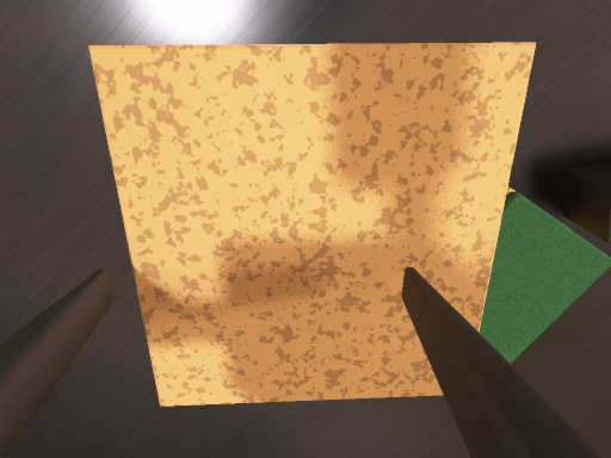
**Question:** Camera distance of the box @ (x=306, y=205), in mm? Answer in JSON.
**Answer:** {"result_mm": 114}

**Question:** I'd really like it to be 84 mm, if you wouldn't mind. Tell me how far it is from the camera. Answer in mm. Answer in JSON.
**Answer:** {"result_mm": 114}

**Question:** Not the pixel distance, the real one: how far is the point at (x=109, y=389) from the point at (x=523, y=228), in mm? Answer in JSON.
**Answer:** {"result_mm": 259}

